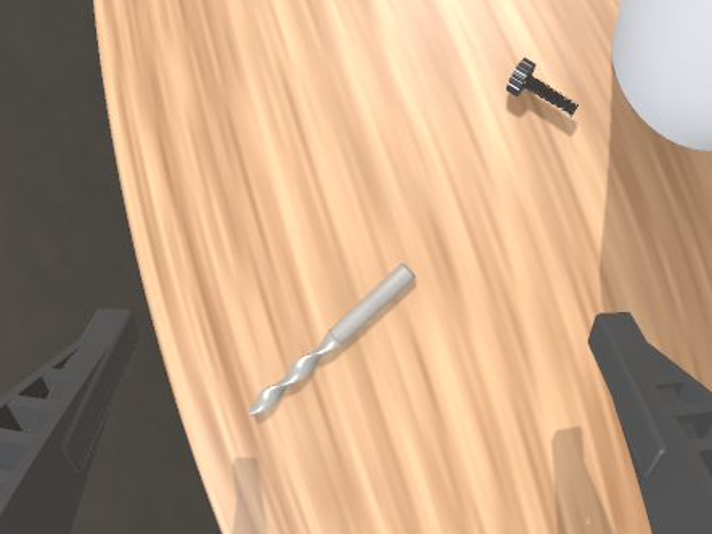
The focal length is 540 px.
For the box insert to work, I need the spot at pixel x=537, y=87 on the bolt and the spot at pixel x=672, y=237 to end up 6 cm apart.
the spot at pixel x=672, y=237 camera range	14.4 cm
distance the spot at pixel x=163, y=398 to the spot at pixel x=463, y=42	72.3 cm
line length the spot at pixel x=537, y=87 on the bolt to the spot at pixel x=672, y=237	6.2 cm
